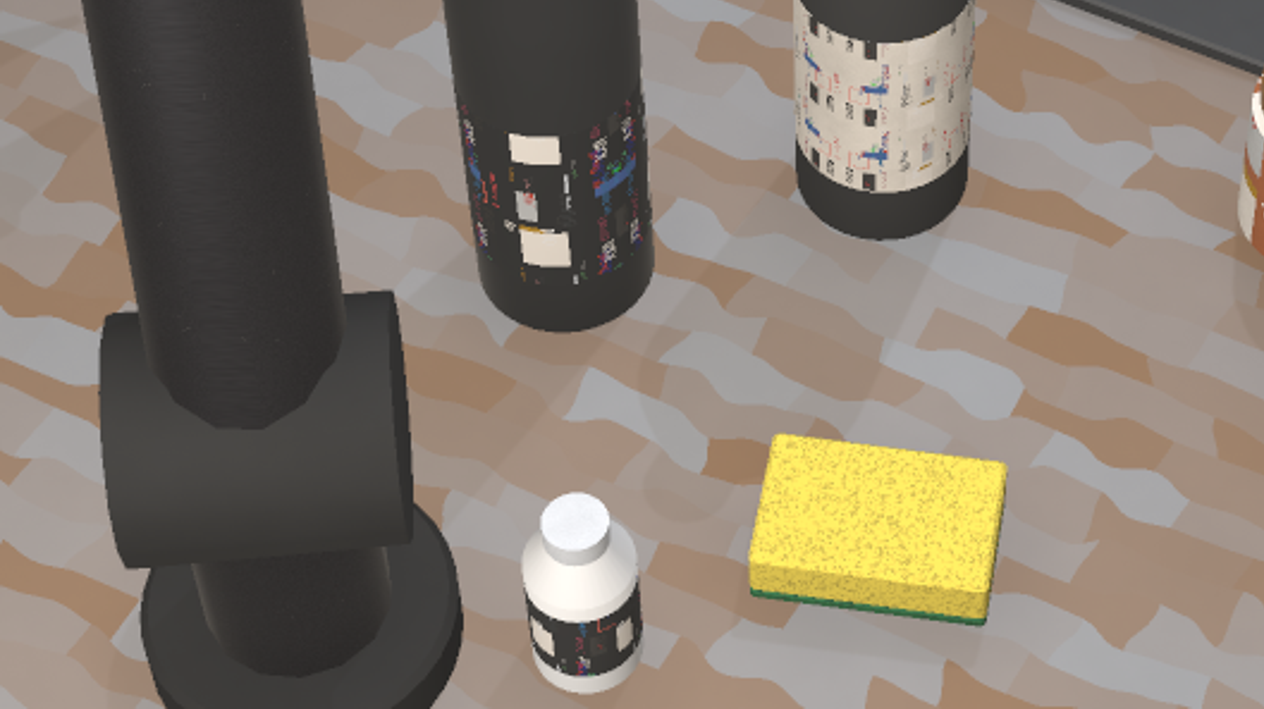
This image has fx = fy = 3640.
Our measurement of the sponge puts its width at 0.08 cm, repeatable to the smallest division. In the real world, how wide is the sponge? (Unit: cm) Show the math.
0.08 cm can't be right, so I'll go by the picture.
Depth: about 170.1 cm
Edges: (866, 609), (887, 448)
Size in the image = sqrt((887 - 866)^2 + (609 - 448)^2) = 162 px
Real size = depth * size in the image / focal length = 170.1 * 162 / 3640 = 7.6 cm
